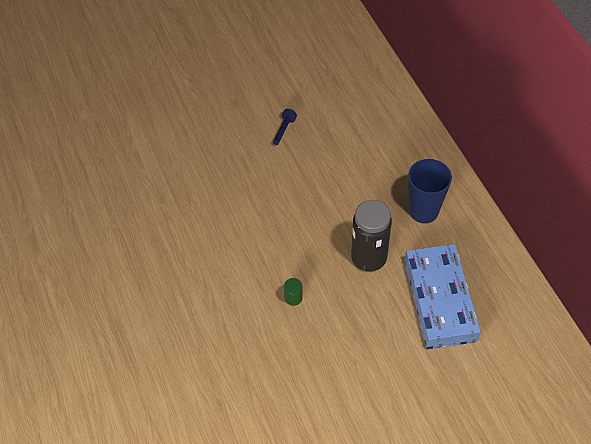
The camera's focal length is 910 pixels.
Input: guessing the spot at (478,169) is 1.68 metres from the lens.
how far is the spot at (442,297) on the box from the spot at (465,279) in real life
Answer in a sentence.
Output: They're about 0.05 metres apart.
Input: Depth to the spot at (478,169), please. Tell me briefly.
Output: 2.35 metres.
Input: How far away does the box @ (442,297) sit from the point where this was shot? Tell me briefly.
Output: Approximately 1.54 metres.
